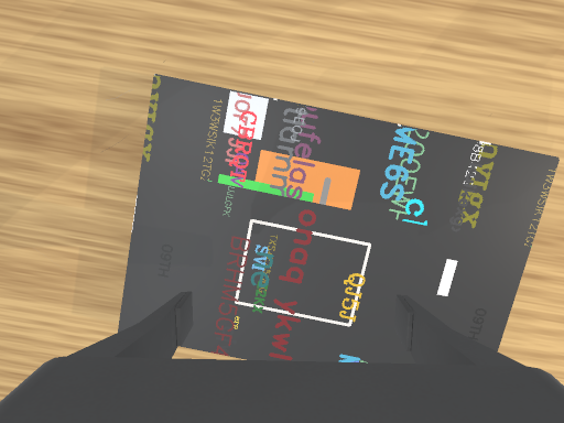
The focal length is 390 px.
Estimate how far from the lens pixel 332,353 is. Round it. 9 inches.
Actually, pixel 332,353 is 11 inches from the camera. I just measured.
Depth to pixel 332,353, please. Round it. 11 inches.
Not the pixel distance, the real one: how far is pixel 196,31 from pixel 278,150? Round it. 4 inches.
